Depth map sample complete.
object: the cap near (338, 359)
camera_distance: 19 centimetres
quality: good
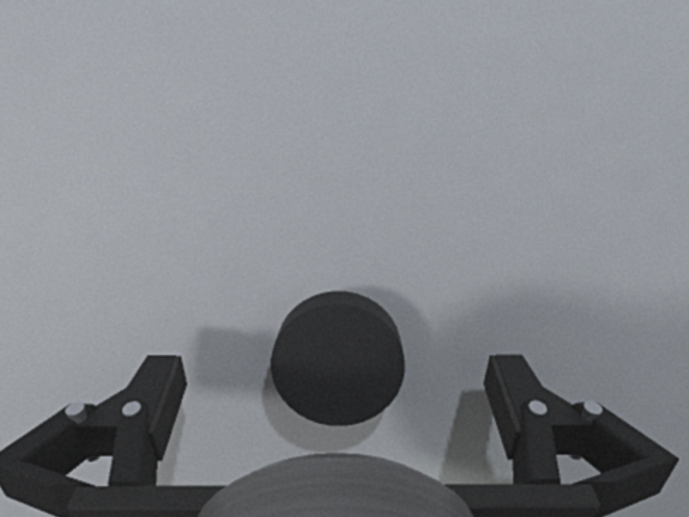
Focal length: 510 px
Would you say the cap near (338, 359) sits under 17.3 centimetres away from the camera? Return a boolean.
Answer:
false
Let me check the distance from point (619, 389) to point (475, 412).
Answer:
approx. 5.8 centimetres
